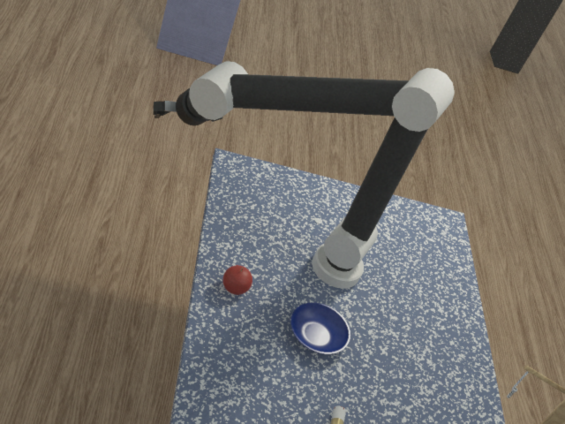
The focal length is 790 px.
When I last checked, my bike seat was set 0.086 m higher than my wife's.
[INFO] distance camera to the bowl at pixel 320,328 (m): 1.76
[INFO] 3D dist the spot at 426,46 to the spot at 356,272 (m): 2.66
